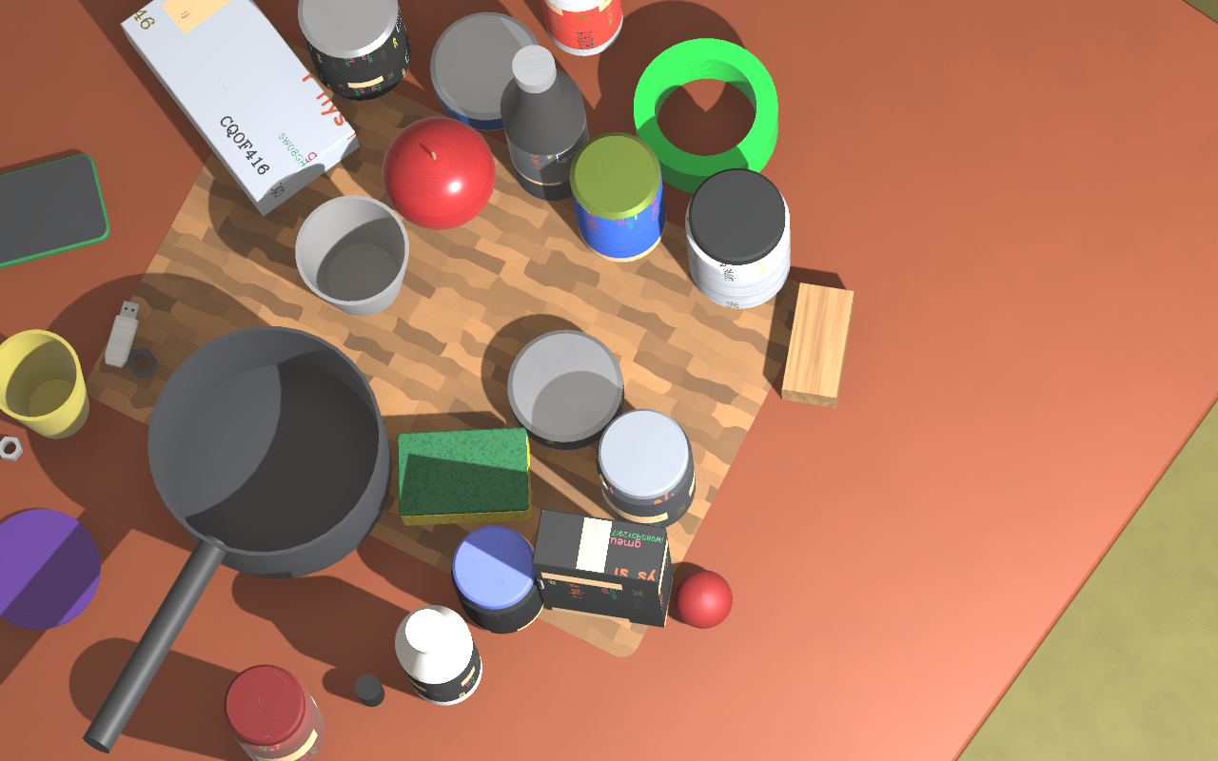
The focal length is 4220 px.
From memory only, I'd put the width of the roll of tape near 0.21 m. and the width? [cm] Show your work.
Distance: about 312.2 cm
Opposite edges: (637, 133), (775, 90)
Size in the image = sqrt((775 - 637)^2 + (133 - 90)^2) = 145 px
Real size = distance * size in the image / focal length = 312.2 * 145 / 4220 = 10.7 cm
